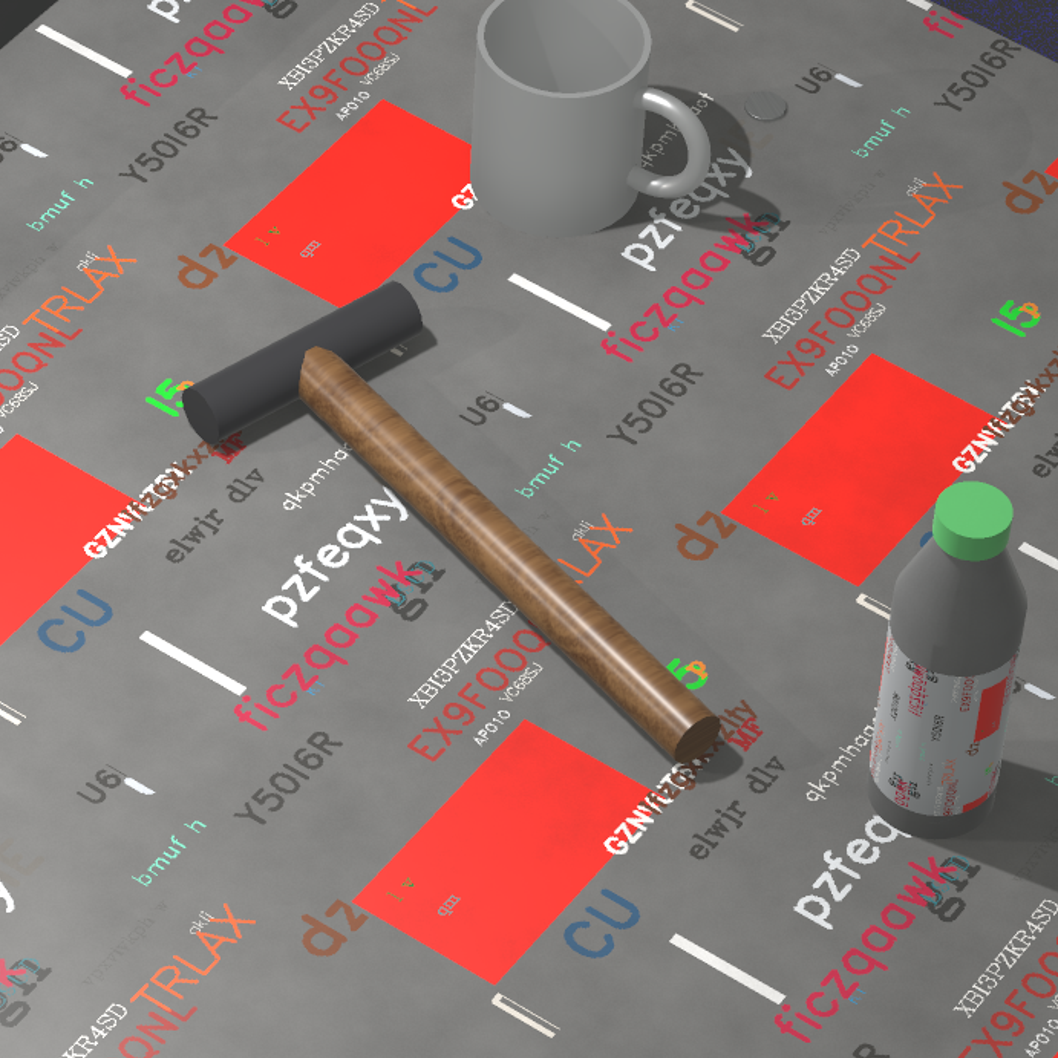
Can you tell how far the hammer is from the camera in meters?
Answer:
about 2.27 m
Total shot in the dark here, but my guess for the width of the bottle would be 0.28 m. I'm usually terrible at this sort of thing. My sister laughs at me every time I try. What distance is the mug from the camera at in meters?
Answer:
about 2.36 m
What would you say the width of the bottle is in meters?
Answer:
about 0.05 m
